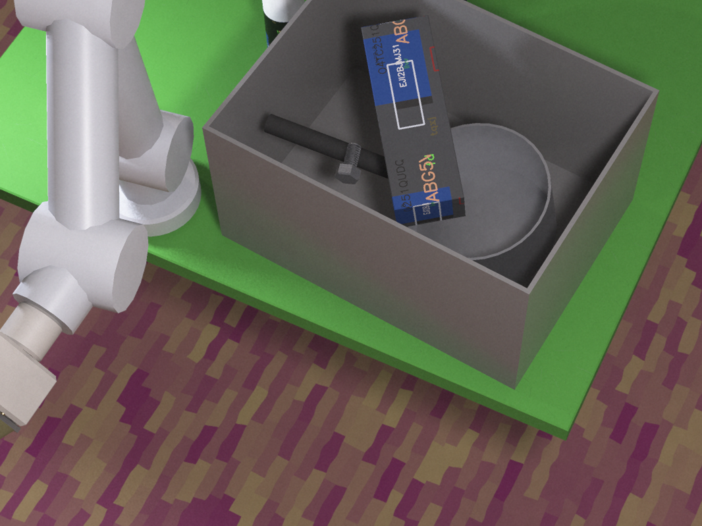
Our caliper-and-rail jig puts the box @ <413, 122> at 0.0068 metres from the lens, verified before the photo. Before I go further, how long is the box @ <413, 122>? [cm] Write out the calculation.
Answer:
0.0068 metres can't be right, so I'll go by the picture.
Depth: about 167.3 cm
Edges: (395, 21), (432, 221)
Span in the image = sqrt((432 - 395)^2 + (221 - 21)^2) = 203 px
Focal length: about 1540 px
Real span = depth * span in the image / focal length = 167.3 * 203 / 1540 = 22.1 cm
